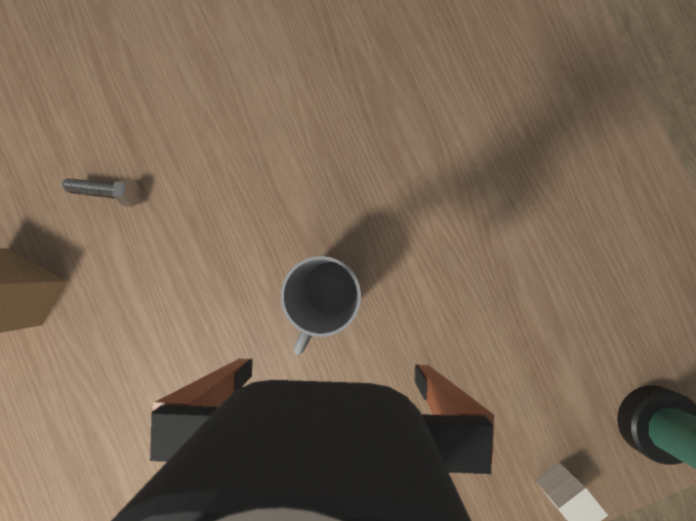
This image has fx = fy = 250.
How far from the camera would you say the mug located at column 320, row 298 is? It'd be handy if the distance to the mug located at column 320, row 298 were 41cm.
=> roughly 34.1cm
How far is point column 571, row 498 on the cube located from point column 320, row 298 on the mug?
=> roughly 37.6cm
